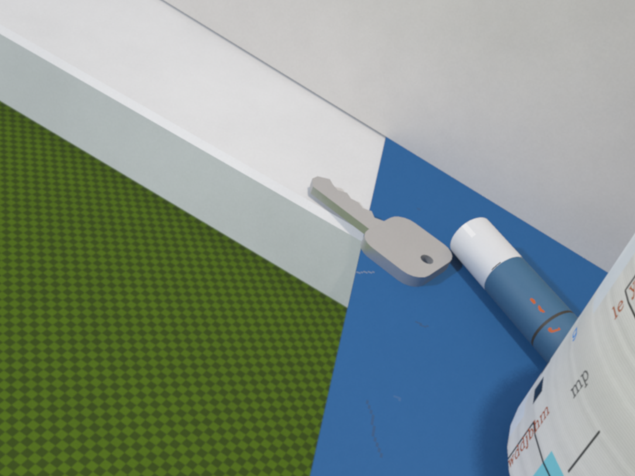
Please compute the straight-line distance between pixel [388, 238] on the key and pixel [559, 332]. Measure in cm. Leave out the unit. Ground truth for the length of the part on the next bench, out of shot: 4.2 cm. 5.6
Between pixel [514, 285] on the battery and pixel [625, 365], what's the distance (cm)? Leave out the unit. 8.1
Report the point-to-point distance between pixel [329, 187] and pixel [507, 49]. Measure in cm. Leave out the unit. 7.2
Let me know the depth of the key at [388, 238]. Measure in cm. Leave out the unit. 24.8
